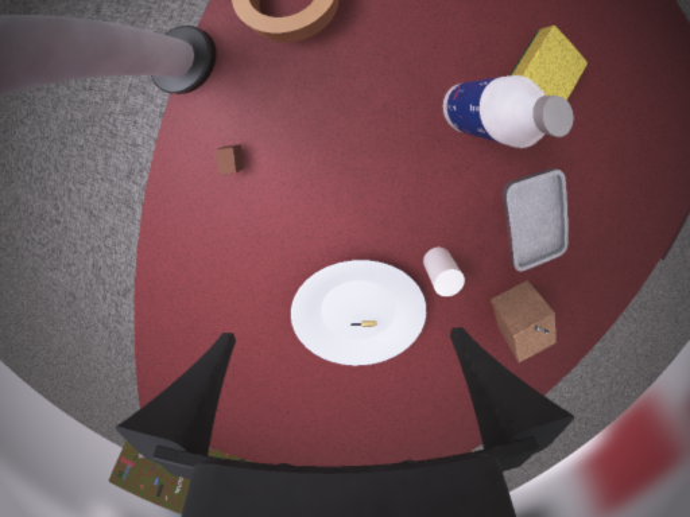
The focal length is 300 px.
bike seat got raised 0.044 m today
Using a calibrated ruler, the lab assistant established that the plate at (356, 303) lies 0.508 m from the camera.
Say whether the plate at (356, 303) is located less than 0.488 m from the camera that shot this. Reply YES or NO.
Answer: NO
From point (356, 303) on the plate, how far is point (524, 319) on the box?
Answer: About 0.292 m
